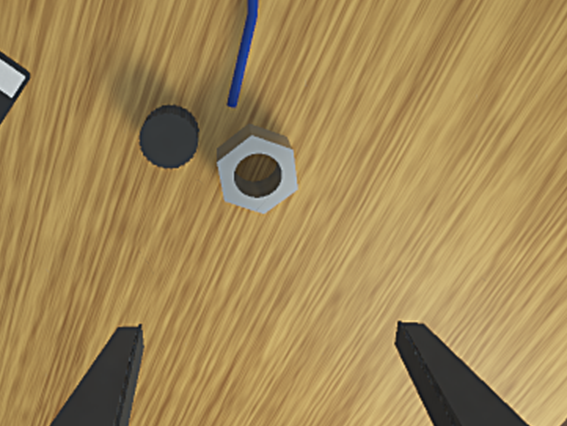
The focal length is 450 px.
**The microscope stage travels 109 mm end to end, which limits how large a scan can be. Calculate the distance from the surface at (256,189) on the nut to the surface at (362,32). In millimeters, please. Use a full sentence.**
The direct distance between the surface at (256,189) on the nut and the surface at (362,32) works out to 96 mm.

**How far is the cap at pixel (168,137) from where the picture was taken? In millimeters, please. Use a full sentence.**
The camera depth at the cap at pixel (168,137) is 215 mm.

